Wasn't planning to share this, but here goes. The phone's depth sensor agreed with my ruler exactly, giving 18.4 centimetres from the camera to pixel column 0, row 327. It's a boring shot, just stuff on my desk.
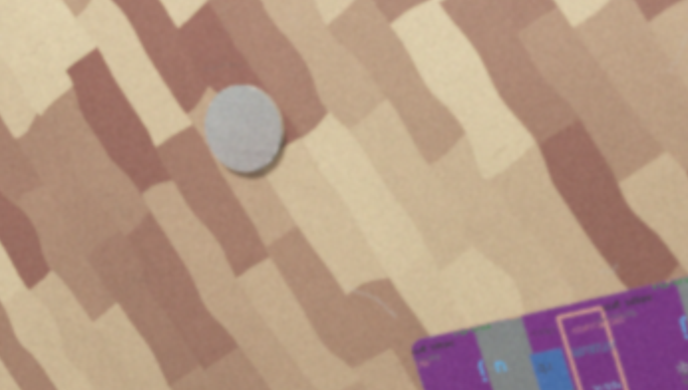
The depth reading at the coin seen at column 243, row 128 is 14.7 centimetres.
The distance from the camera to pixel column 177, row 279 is 16.1 centimetres.
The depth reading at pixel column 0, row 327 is 18.4 centimetres.
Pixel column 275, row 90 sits 14.5 centimetres from the camera.
